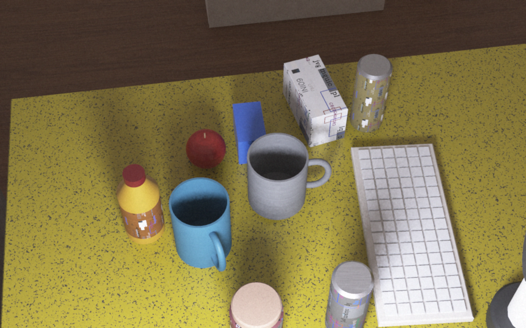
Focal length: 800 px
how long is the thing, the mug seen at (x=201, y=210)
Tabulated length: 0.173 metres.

0.173 metres

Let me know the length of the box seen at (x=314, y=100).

0.185 metres

